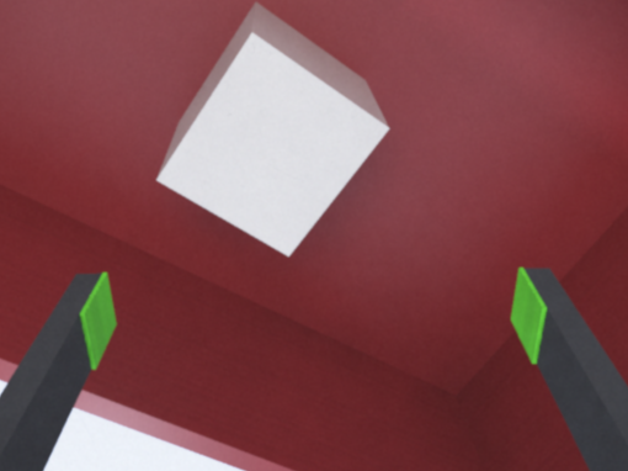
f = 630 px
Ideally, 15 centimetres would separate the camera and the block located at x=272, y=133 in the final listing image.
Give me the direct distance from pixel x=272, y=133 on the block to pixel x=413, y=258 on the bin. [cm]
About 10.6 centimetres.

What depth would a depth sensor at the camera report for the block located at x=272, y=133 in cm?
About 17.8 centimetres.

